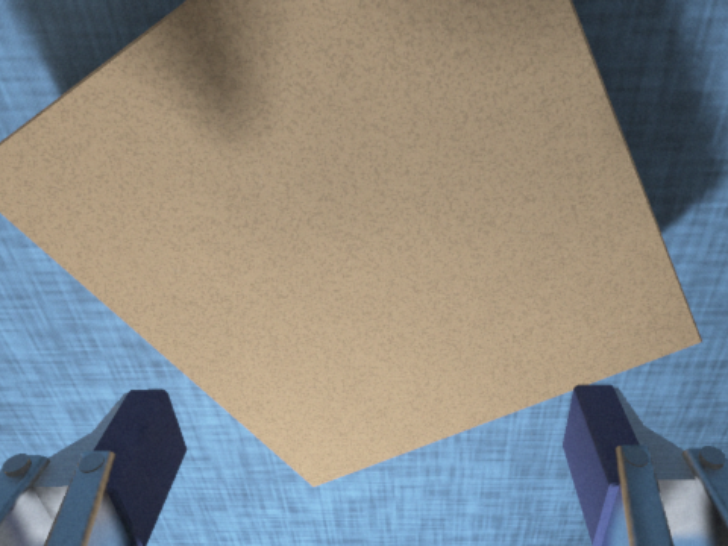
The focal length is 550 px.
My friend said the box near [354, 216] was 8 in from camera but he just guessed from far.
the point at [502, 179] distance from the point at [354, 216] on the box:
2 in
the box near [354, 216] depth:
7.3 in
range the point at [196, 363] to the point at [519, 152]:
6 in
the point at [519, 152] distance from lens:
6.6 in
